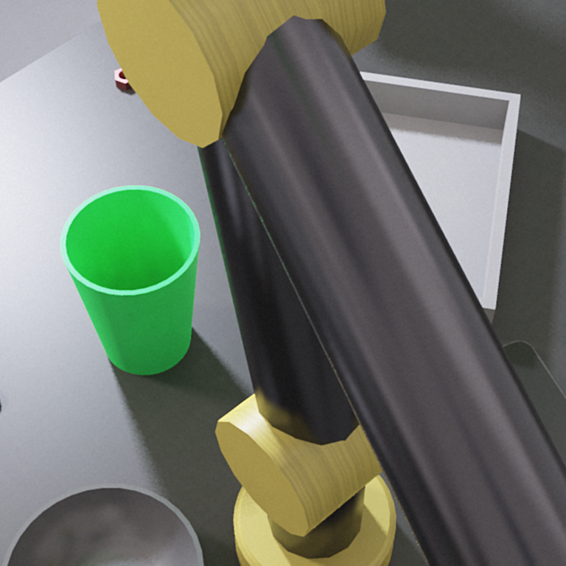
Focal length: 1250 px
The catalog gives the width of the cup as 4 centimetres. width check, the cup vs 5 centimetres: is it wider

no

